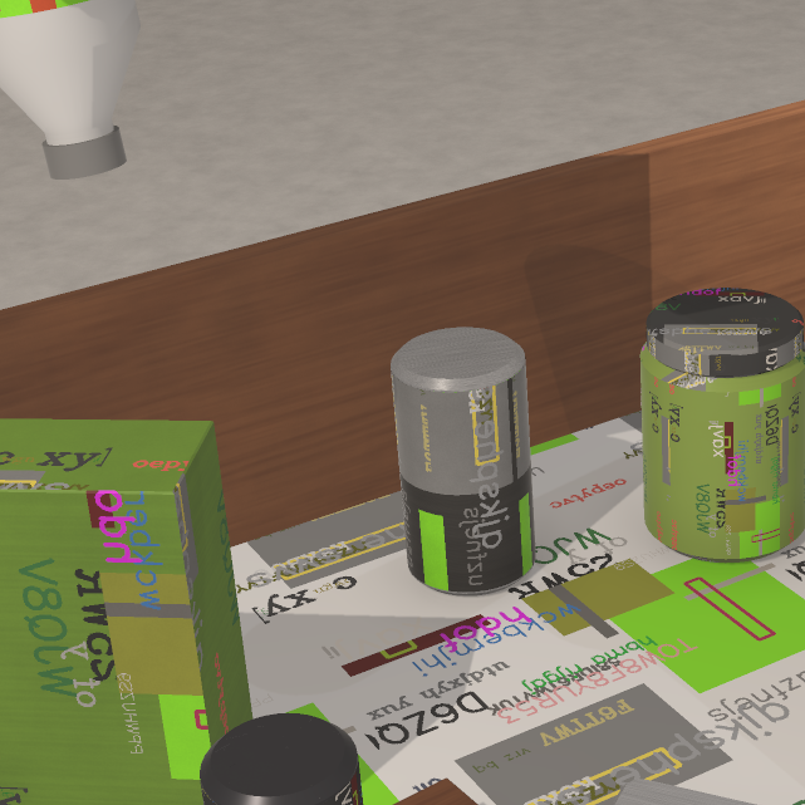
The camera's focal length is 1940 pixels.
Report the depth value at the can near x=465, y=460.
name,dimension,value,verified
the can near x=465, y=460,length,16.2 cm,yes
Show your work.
Physical size = 16.2 cm (given)
Opposite edges: (456, 327), (470, 596)
Size in pixels = sqrt((470 - 456)^2 + (596 - 327)^2) = 269 px
Depth = focal length * physical size / size in pixels = 1940 * 16.2 / 269 = 116.8 cm
